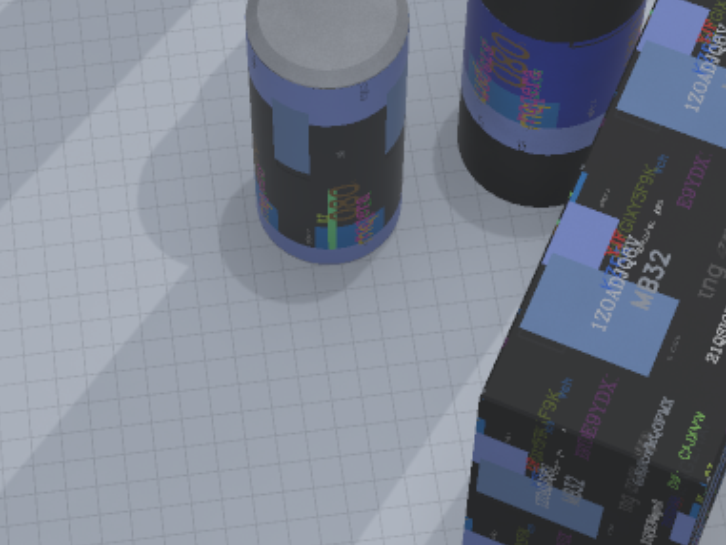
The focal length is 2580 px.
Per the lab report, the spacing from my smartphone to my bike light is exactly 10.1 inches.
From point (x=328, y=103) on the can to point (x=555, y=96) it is 3.5 inches.
